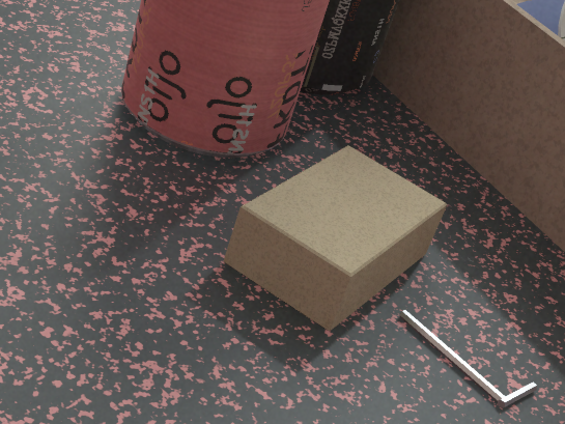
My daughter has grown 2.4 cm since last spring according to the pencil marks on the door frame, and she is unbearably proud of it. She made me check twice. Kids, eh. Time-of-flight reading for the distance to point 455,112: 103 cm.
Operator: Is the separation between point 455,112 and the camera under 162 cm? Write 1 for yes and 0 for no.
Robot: 1
